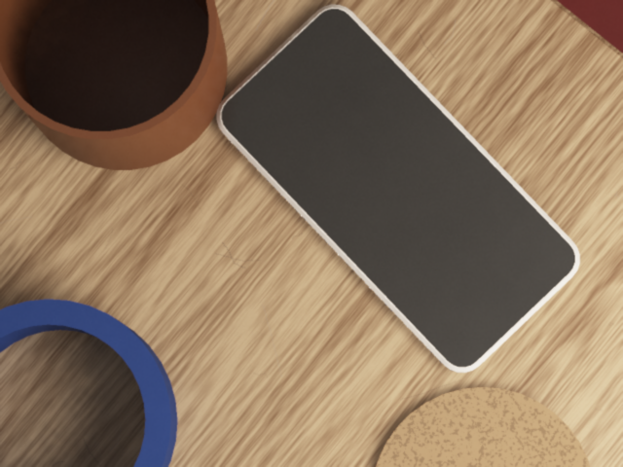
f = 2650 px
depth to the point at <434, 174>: 42.8 inches
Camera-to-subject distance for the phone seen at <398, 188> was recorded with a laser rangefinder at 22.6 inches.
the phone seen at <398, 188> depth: 22.6 inches
